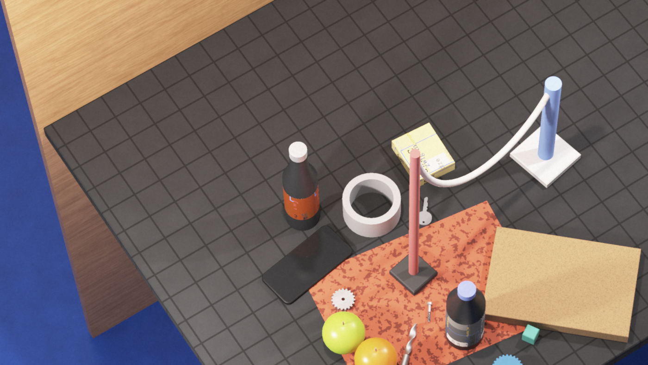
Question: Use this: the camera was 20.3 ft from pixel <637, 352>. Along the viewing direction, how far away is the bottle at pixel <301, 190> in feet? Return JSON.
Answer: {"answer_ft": 16.4}

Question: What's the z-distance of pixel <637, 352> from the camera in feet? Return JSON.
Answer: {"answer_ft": 20.3}

